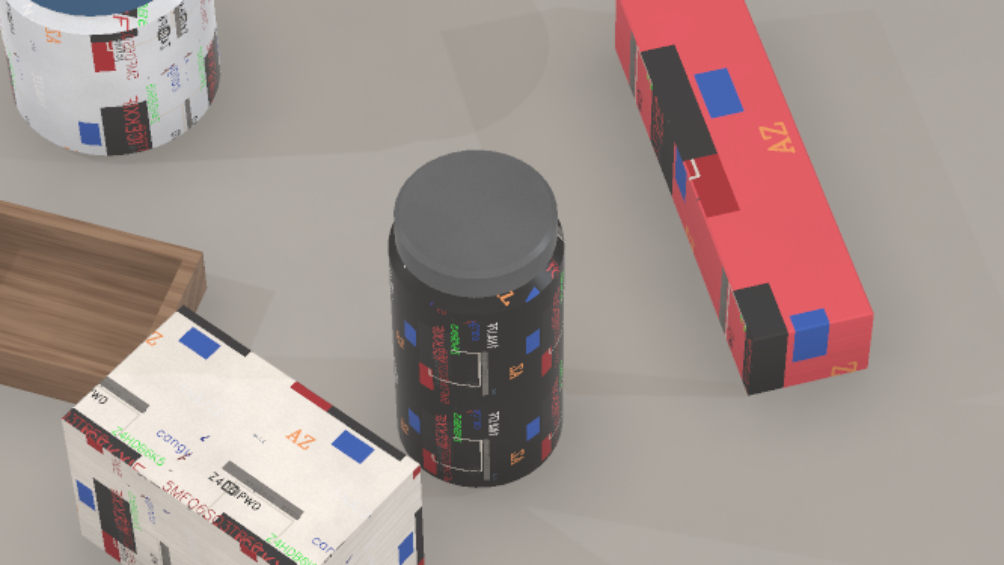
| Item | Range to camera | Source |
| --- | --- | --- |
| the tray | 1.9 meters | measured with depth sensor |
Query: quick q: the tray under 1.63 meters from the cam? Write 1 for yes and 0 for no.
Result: 0
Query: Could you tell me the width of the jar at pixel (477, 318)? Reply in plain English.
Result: 0.08 meters wide.
